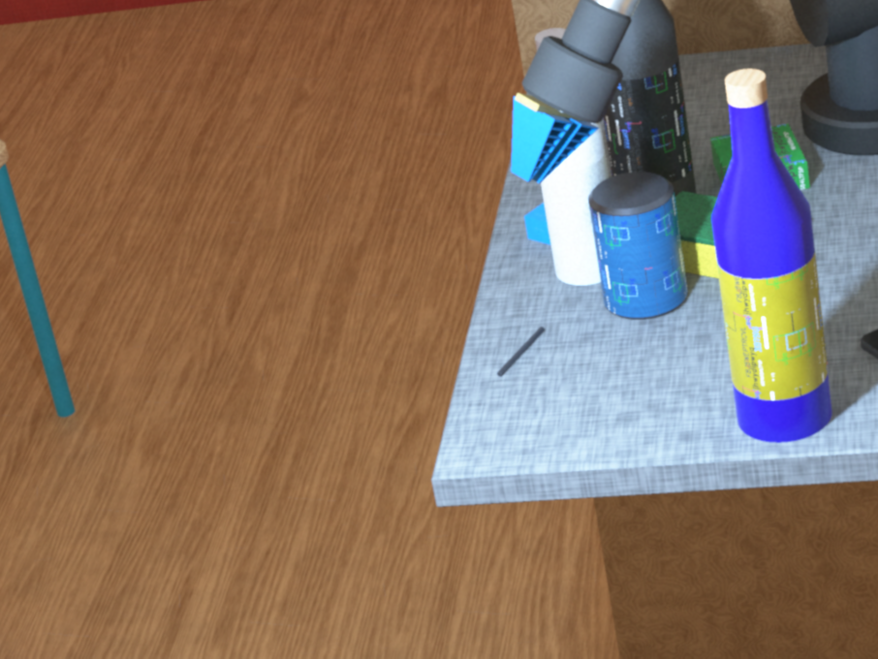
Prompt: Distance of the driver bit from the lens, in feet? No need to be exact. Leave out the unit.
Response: 7

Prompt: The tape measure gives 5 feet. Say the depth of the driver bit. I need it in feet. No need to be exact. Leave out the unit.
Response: 5

